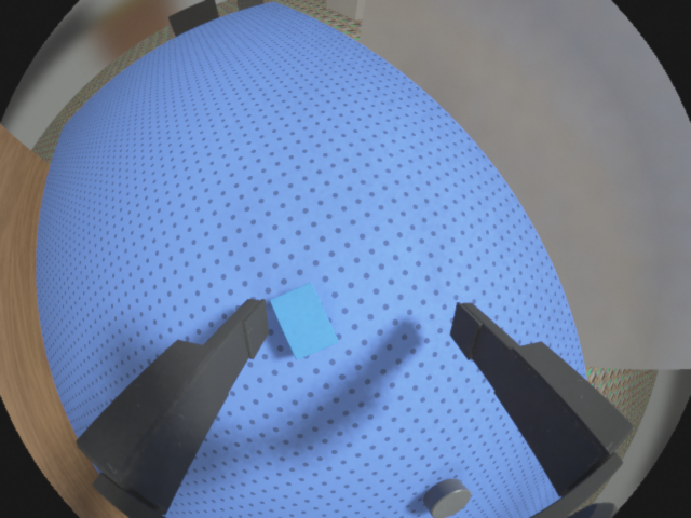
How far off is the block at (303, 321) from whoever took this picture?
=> about 12.4 centimetres
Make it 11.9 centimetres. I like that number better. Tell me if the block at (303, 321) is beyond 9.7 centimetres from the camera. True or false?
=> true
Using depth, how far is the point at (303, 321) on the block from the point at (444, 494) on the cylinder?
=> about 18.3 centimetres
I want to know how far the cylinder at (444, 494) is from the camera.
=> about 10 centimetres
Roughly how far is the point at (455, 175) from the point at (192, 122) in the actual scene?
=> about 26.6 centimetres
